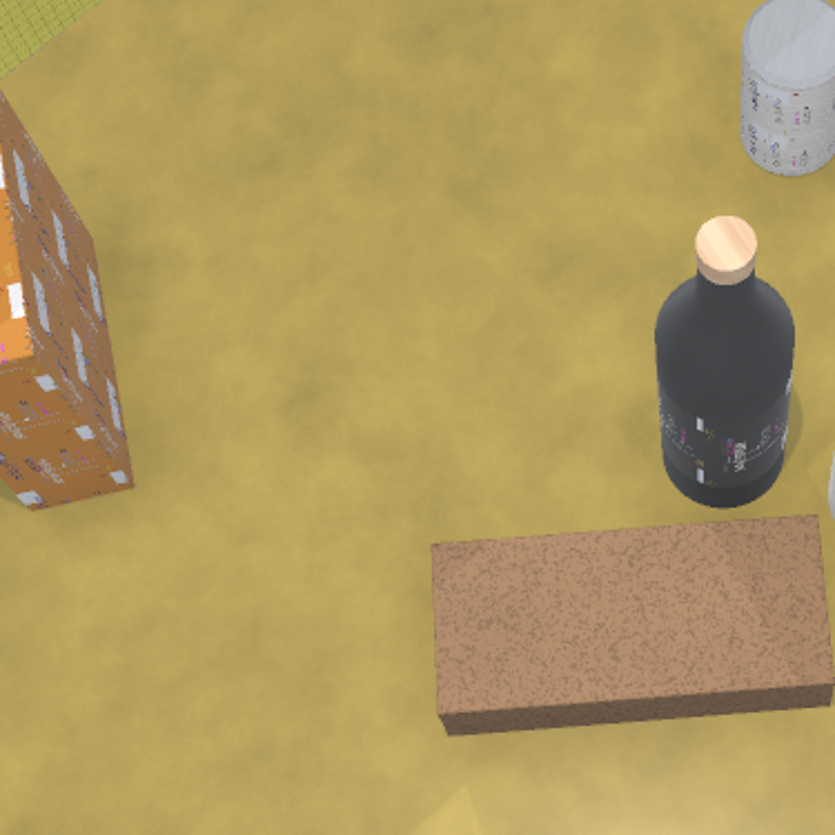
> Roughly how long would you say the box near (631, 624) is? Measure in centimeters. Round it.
~23cm
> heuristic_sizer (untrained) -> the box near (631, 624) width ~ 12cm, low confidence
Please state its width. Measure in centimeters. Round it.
~11cm
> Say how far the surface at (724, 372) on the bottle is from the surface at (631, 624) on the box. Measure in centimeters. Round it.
~18cm
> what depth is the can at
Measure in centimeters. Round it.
~132cm
